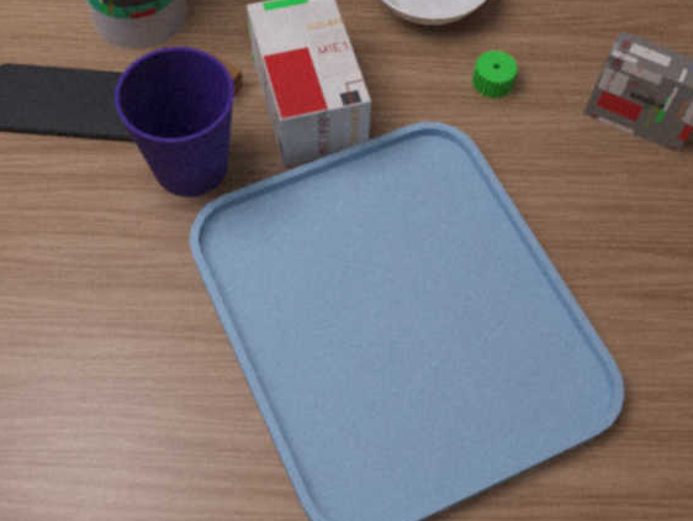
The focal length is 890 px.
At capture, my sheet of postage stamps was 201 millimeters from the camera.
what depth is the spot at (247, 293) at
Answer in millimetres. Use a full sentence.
Seen from the camera, the spot at (247, 293) lies at a depth of 705 millimeters.
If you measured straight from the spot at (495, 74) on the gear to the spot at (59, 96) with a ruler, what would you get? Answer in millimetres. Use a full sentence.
Measured point to point, the spot at (495, 74) on the gear and the spot at (59, 96) are 383 millimeters apart.
